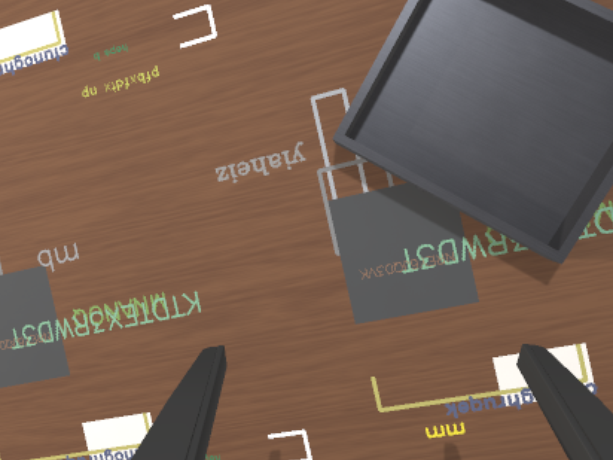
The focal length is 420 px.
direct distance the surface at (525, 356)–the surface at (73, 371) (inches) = 10.2
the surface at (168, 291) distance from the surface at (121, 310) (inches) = 1.3
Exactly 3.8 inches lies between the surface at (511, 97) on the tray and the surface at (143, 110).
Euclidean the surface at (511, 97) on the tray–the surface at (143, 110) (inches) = 3.8
